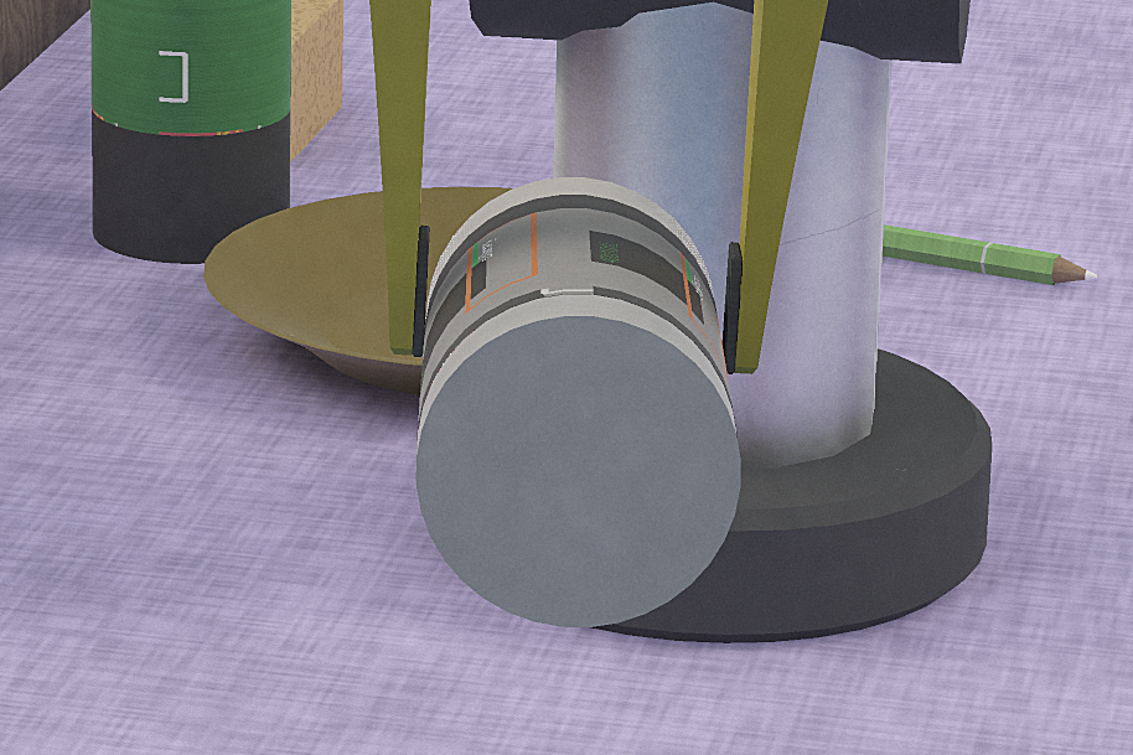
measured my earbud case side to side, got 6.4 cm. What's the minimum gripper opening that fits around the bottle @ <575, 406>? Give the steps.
Depth: about 81.8 cm
Edge pixels: (419, 402), (730, 402)
Span in pixels = 730 - 419 = 311 px
Focal length: about 4750 px
Actual span = depth * span in pixels / focal length = 81.8 * 311 / 4750 = 5.4 cm
